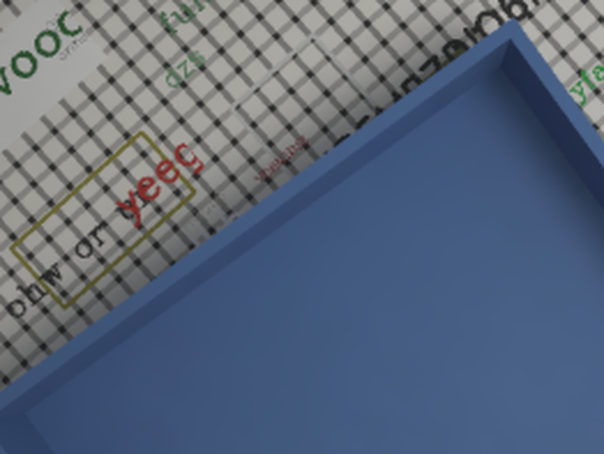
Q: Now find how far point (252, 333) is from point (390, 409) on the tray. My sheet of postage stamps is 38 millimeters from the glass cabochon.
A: 71 millimeters.
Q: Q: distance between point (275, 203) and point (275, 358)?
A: 76 millimeters.
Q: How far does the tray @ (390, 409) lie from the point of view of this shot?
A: 393 millimeters.
